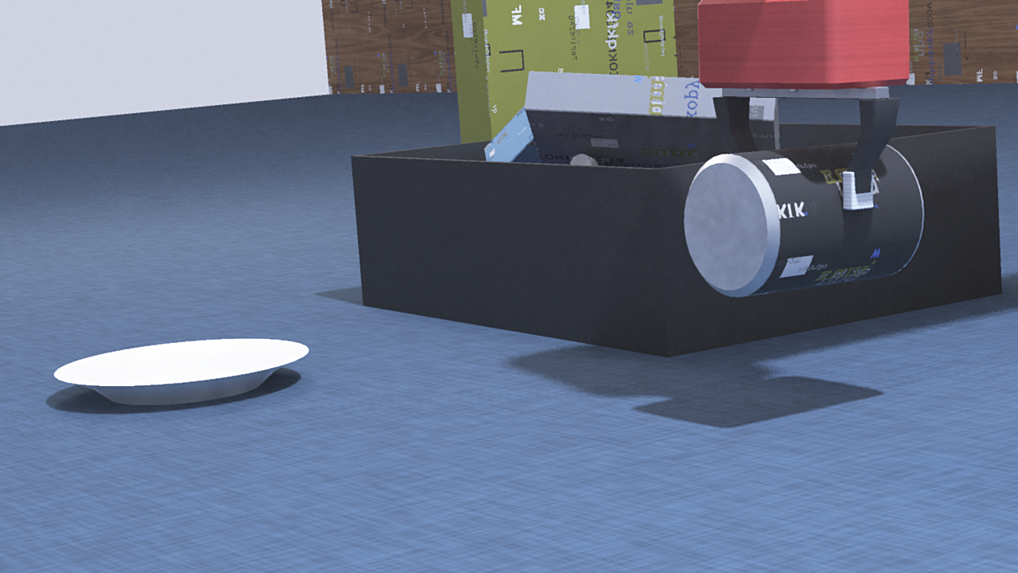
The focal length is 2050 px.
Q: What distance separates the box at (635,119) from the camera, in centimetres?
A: 147 cm
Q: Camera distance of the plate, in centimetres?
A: 136 cm
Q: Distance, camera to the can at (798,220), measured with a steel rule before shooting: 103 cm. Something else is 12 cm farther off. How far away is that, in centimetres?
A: 115 cm
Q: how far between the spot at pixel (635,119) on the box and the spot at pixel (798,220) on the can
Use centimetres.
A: 44 cm
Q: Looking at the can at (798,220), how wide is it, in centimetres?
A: 7 cm
